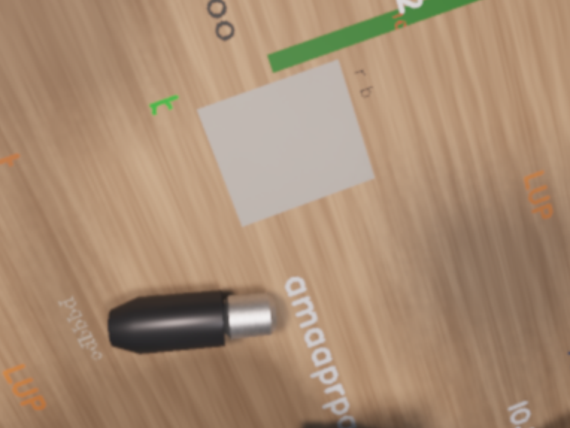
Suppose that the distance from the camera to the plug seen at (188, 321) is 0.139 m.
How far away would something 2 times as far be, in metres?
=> 0.278 m
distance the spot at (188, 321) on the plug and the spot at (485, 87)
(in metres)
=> ~0.101 m
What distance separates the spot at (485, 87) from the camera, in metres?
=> ~0.149 m
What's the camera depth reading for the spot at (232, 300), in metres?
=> ~0.144 m
